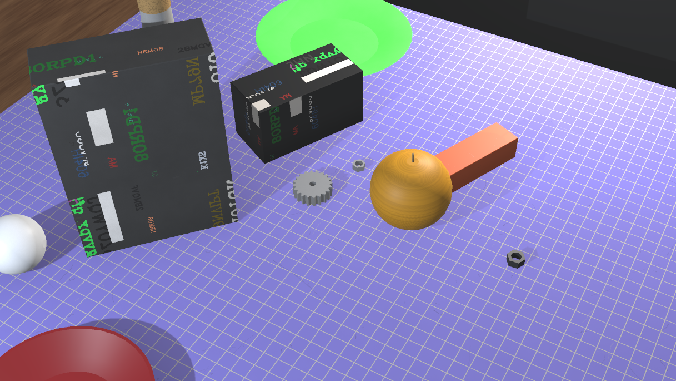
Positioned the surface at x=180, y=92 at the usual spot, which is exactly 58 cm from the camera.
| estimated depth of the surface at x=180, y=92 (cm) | 58 |
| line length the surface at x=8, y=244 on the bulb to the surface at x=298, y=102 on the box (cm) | 25 |
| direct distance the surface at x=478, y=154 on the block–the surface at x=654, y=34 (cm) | 30.5 |
